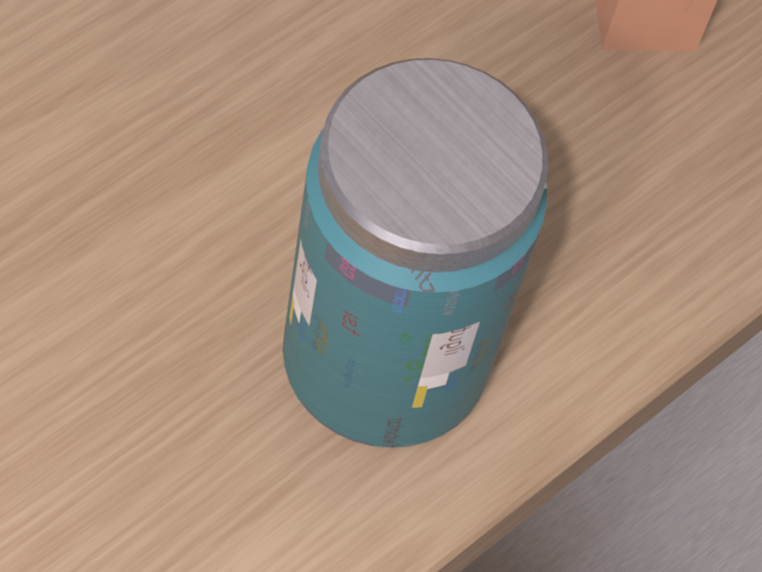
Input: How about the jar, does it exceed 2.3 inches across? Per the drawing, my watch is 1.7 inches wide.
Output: Yes.
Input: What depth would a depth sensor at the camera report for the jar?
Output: Roughly 23.1 inches.
